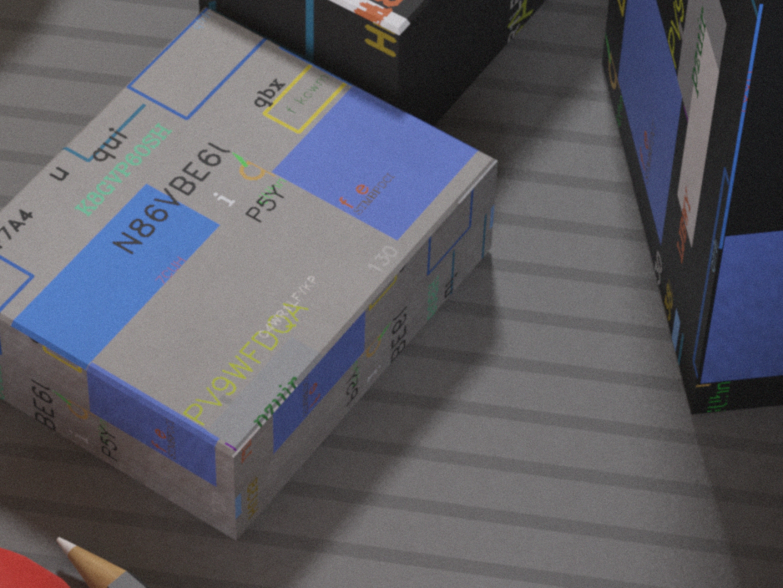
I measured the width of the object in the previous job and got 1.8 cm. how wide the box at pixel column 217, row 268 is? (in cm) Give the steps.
Distance ≈ 58.5 cm
Endpoints: (62, 435), (362, 90)
Apparent size = √((362 − 62)² + (435 − 90)²) = 457 px
Focal length ≈ 3100 px
Real size = distance × apparent size ÷ focal length = 58.5 × 457 ÷ 3100 = 8.6 cm
